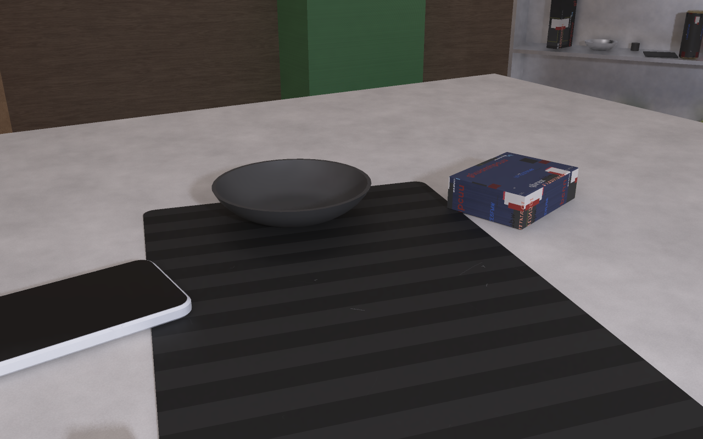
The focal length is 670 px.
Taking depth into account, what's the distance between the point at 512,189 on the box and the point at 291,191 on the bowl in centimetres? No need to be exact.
About 18 cm, straight-line.
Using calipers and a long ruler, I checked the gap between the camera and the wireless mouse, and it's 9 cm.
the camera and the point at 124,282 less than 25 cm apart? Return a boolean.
False
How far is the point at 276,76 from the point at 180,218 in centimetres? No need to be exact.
Looks like 259 cm.
